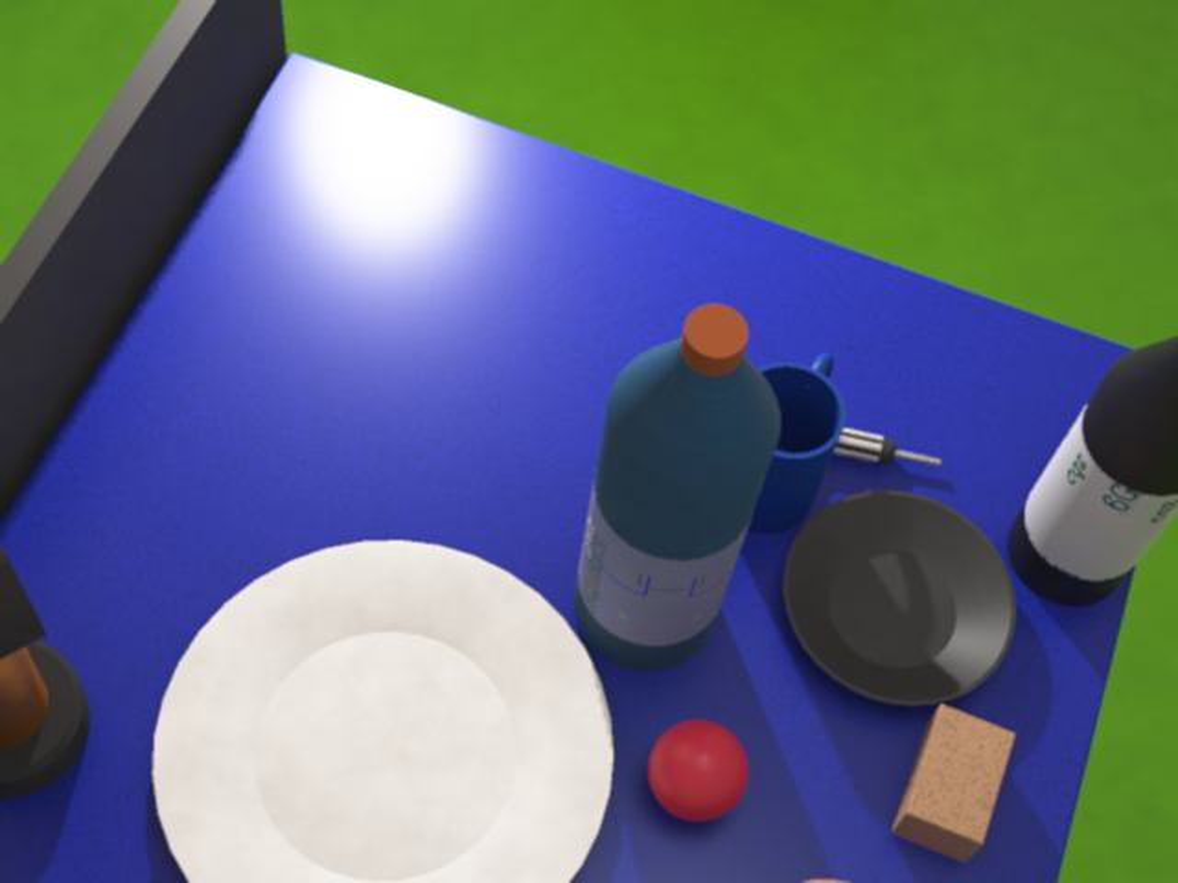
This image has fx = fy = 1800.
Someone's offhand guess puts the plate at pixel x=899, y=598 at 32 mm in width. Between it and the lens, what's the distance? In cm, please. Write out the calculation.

Actual size ≈ 14.1 cm
Endpoints: (794, 545), (1005, 650)
Size in the image = √((1005 − 794)² + (650 − 545)²) = 236 px
Depth = focal length × actual size ÷ size in the image = 1800 × 14.1 ÷ 236 = 107.5 cm
